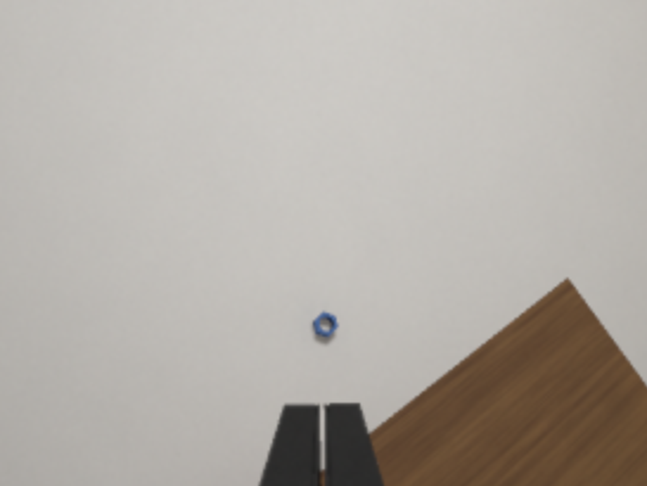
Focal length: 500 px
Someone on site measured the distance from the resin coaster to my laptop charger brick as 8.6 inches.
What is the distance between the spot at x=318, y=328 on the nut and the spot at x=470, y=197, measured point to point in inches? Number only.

4.3

